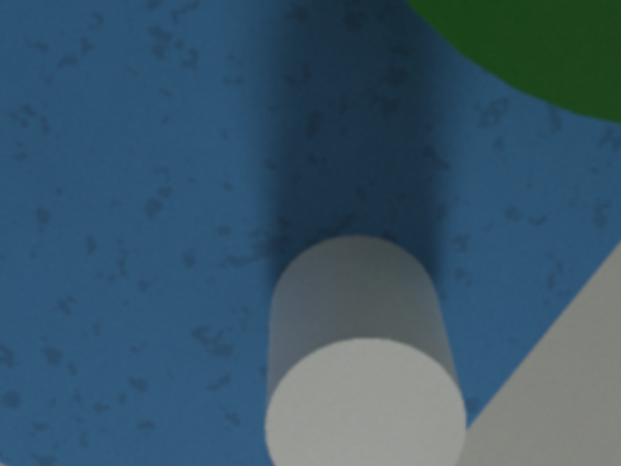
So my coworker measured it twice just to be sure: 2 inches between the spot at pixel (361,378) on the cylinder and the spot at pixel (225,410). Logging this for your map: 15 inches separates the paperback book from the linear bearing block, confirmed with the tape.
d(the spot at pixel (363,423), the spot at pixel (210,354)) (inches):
2
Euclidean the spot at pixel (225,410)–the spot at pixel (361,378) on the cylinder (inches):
2
